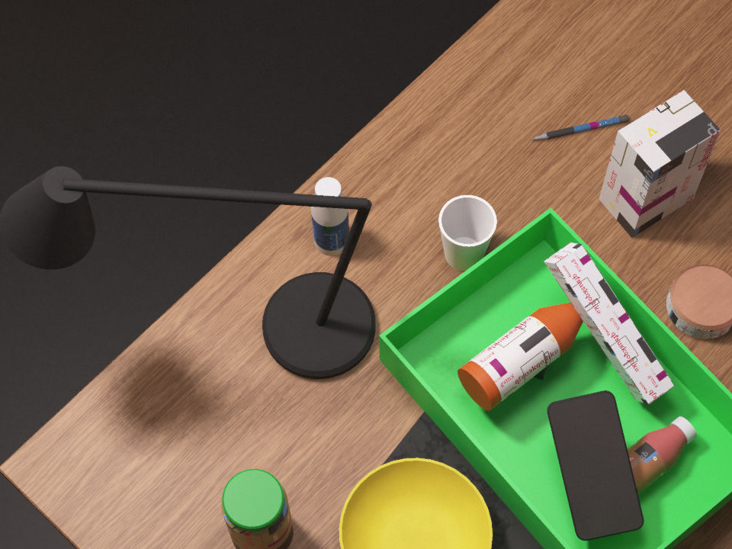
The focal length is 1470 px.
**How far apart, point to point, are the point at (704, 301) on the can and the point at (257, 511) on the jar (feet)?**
About 1.9 ft

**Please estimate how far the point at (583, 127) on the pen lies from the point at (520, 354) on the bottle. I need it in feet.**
About 1.2 ft

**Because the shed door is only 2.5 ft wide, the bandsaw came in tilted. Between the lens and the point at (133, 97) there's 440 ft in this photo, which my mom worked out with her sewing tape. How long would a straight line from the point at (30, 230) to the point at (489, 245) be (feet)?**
About 2 ft

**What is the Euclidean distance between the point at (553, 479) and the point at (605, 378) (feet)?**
About 0.5 ft

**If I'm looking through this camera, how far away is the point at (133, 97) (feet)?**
That 440 ft doesn't fit this picture. I'd estimate 9.3 ft.

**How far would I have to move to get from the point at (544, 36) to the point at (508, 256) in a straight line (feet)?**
About 1.1 ft

